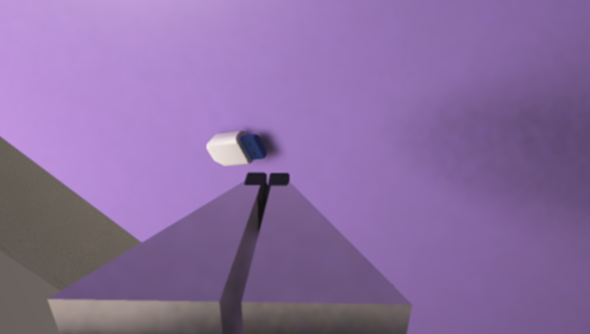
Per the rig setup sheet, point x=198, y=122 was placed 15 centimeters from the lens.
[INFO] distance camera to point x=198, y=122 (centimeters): 15
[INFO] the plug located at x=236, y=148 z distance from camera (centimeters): 14
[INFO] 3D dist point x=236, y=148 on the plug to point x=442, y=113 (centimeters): 8
